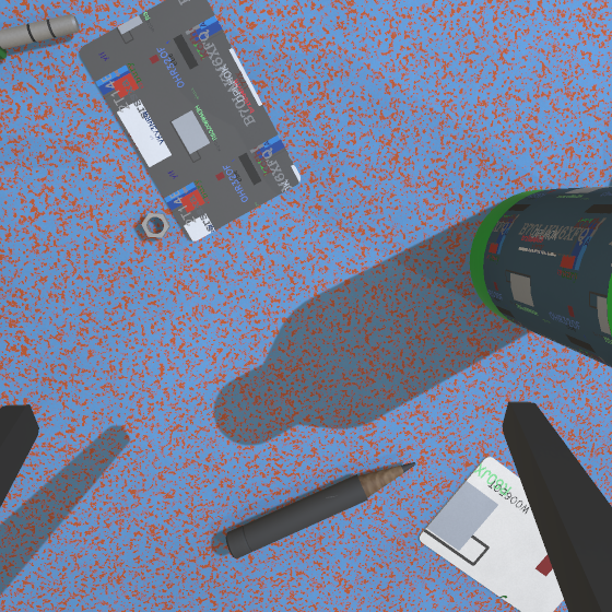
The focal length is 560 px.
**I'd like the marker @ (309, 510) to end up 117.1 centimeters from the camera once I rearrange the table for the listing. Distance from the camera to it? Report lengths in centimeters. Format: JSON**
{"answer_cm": 25.2}

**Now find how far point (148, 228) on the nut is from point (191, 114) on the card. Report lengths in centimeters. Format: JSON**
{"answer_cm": 5}

